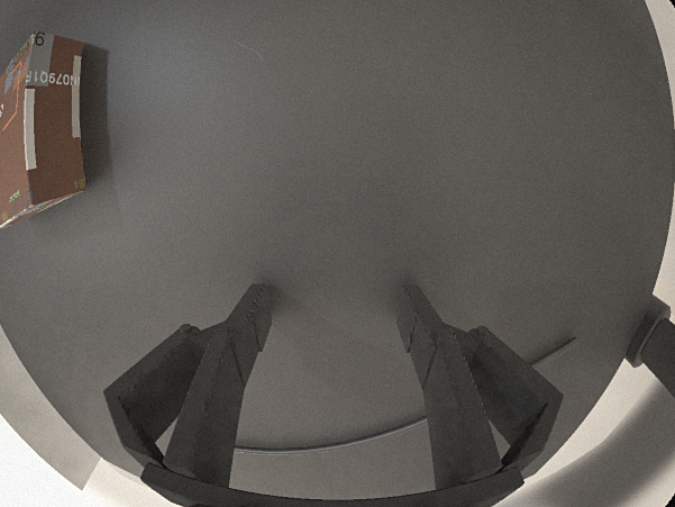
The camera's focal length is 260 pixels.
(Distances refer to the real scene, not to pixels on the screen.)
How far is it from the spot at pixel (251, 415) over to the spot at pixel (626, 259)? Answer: 32.4 centimeters
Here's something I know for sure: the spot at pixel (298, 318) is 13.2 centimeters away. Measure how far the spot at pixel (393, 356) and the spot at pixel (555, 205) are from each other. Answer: 12.7 centimeters
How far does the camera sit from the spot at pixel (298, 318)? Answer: 13.2 centimeters
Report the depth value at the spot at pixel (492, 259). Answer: 11.9 centimeters
